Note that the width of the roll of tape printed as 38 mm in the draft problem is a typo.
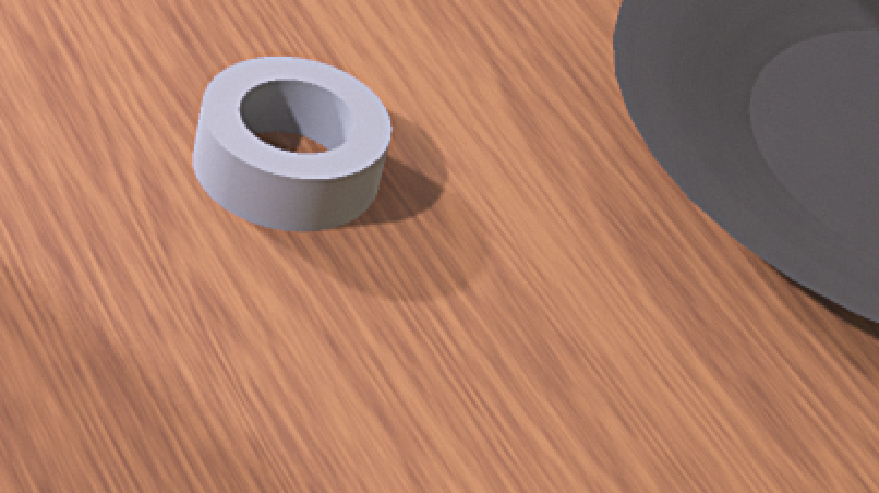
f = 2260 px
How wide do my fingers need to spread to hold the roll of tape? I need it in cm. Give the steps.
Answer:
Distance from the camera ~ 60.9 cm
Opposite edges: (199, 126), (383, 162)
Apparent size = sqrt((383 - 199)**2 + (162 - 126)**2) = 187 px
True size = distance from the camera * apparent size / focal length = 60.9 * 187 / 2260 = 5.0 cm
